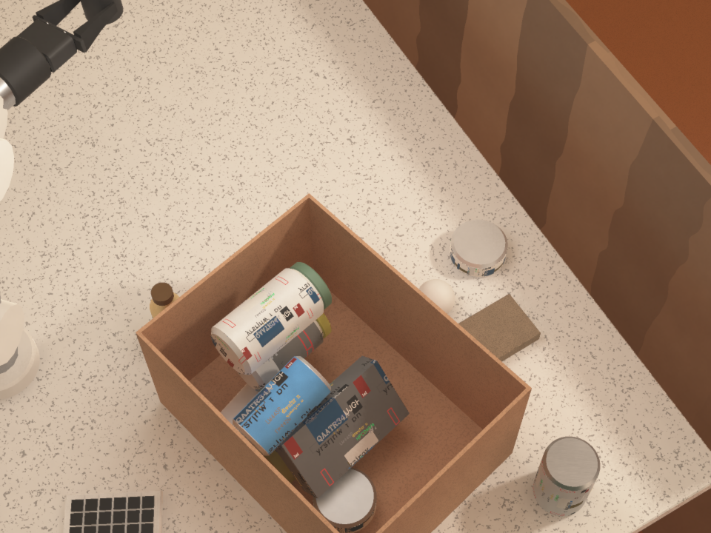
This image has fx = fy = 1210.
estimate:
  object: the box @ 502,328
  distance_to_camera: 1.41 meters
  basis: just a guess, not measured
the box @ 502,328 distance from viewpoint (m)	1.75
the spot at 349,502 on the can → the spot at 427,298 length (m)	0.29
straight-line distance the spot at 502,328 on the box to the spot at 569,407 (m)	0.15
